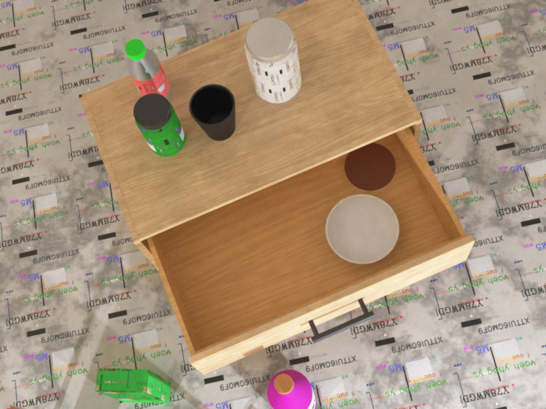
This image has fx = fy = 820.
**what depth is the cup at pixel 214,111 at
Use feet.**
4.4 feet

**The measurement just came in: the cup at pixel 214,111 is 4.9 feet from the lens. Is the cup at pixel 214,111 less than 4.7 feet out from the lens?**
No

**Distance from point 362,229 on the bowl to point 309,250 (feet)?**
0.4 feet

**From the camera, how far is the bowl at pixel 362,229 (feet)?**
5.1 feet

